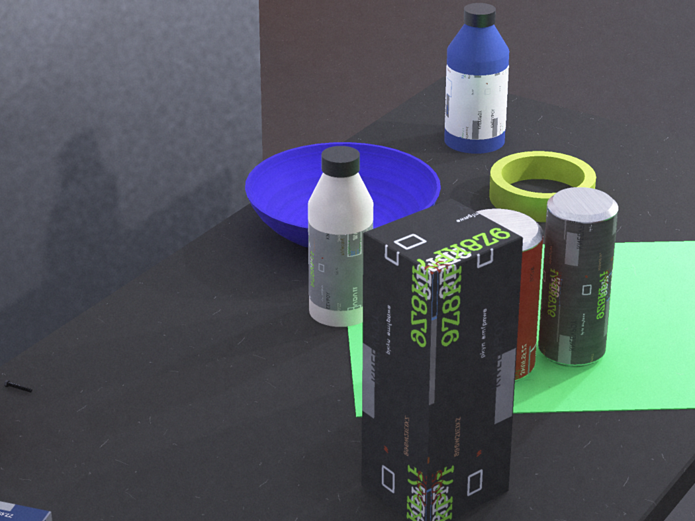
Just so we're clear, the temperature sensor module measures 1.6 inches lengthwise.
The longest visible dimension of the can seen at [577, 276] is 6 inches.
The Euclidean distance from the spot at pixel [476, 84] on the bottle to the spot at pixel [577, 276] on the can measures 15 inches.
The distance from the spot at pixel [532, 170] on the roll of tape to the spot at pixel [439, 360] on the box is 22 inches.
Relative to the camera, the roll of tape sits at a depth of 65 inches.
